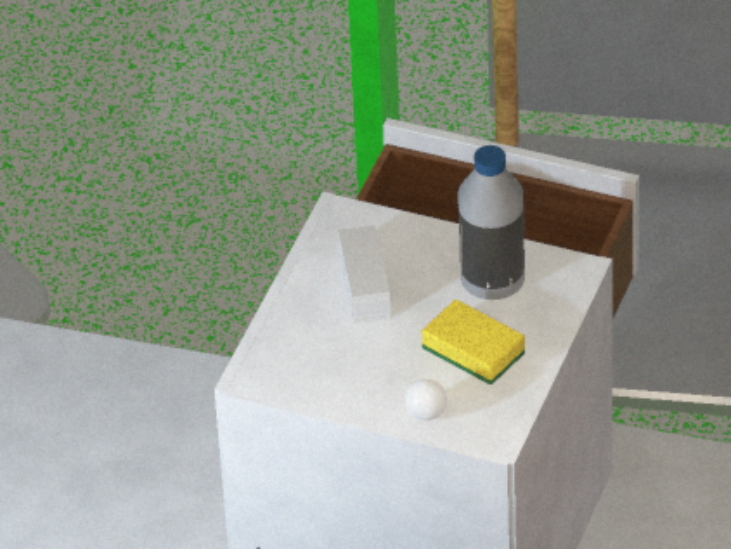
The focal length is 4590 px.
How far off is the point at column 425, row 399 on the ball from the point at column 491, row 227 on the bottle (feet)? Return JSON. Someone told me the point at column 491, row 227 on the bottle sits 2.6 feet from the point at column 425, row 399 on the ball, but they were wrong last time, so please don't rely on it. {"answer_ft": 0.6}
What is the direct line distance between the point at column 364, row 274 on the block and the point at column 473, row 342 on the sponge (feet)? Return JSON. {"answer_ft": 0.4}
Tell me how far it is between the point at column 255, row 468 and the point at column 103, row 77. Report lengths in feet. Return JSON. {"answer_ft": 6.2}
